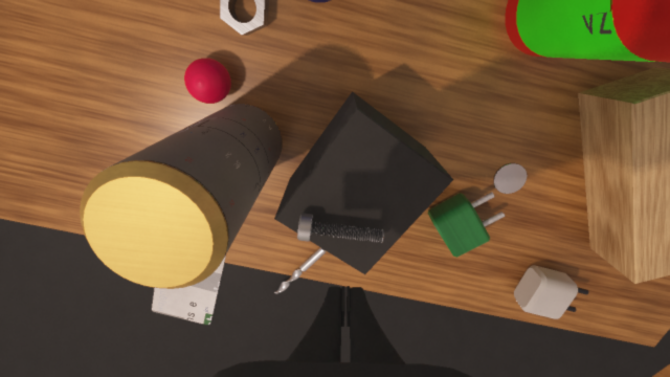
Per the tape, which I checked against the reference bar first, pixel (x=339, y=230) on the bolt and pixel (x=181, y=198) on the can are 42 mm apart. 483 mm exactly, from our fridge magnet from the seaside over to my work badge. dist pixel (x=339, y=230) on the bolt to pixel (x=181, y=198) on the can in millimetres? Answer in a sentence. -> In the real scene, pixel (x=339, y=230) on the bolt and pixel (x=181, y=198) on the can are separated by 42 mm, point to point.
